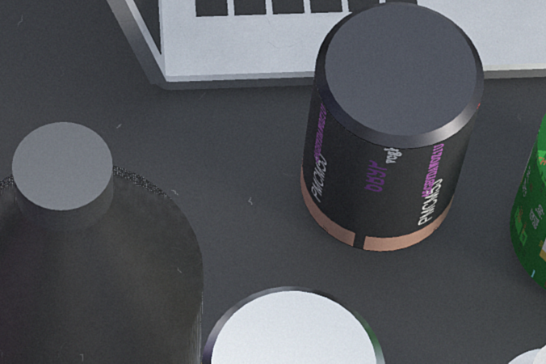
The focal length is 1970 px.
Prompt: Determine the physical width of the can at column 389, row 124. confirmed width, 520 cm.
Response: That 520 cm doesn't fit this picture. I'd estimate 7.2 cm.

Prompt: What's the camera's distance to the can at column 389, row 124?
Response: Around 84 cm.

